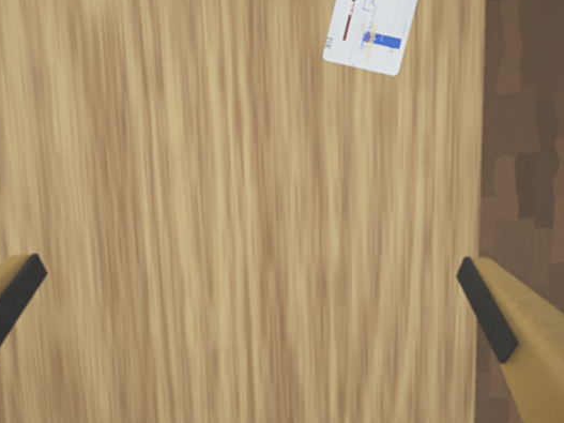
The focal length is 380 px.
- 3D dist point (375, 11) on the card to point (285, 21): 6 cm
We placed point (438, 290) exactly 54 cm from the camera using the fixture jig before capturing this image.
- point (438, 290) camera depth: 54 cm
